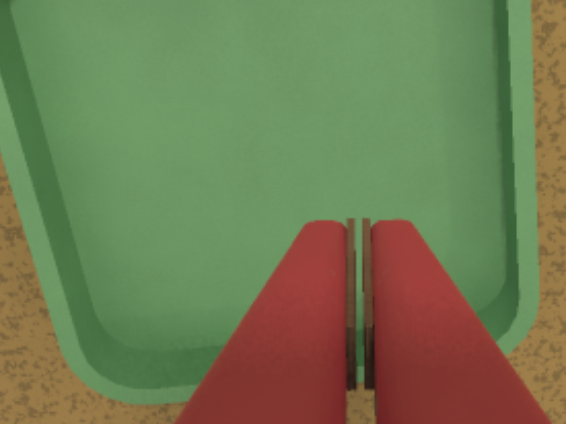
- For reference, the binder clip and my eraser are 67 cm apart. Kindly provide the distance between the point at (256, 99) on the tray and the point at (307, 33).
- Approximately 2 cm.
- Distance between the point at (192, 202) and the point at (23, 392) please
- roughly 9 cm
